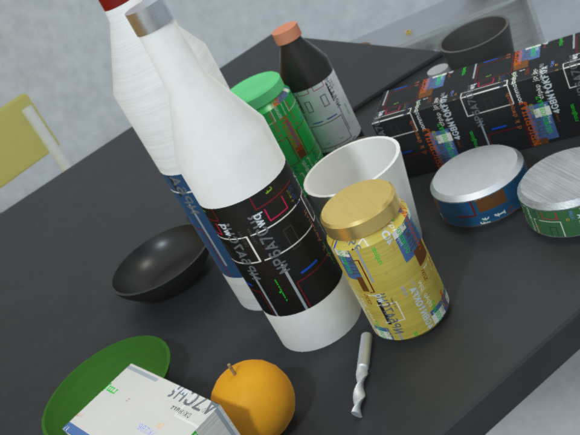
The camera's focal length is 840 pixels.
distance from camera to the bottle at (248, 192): 62.1 centimeters.
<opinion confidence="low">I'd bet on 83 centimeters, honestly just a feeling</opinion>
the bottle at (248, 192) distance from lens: 62.1 centimeters.
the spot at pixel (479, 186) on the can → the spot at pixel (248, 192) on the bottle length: 21.5 centimeters.
